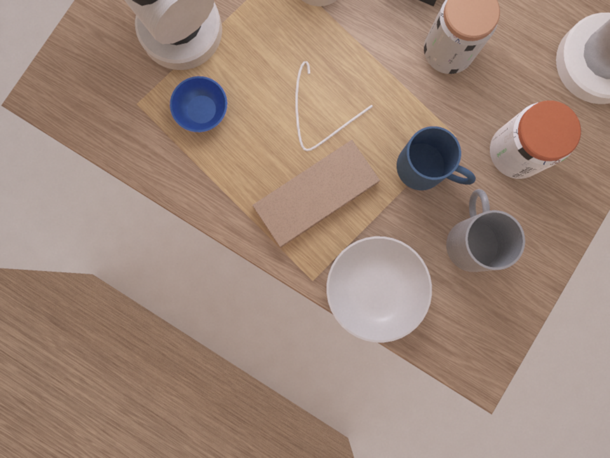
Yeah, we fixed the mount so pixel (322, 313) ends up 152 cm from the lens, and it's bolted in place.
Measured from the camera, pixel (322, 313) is 152 cm away.
